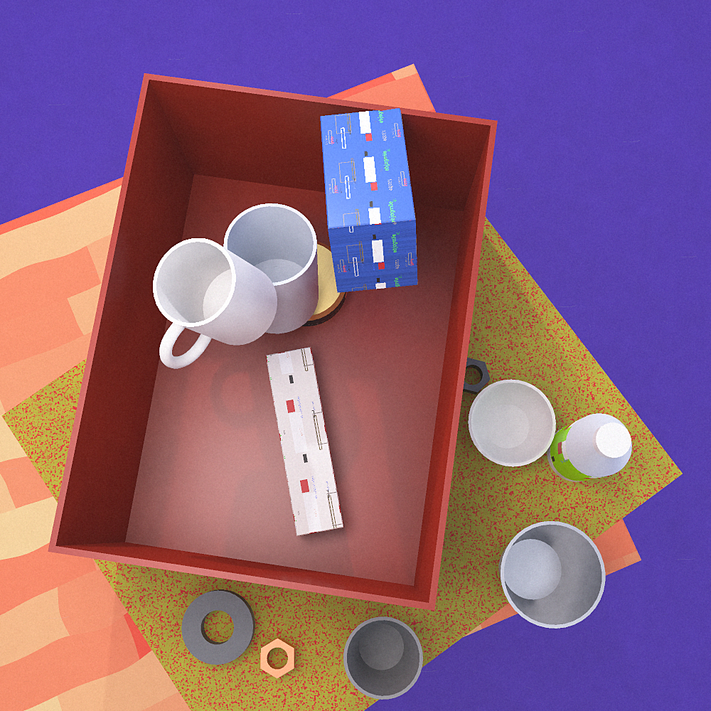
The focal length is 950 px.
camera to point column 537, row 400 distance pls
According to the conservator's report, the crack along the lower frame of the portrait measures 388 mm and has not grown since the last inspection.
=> about 945 mm
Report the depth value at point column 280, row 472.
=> about 954 mm
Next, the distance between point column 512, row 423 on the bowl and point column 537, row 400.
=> about 36 mm
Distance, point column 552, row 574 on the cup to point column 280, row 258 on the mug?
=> about 414 mm
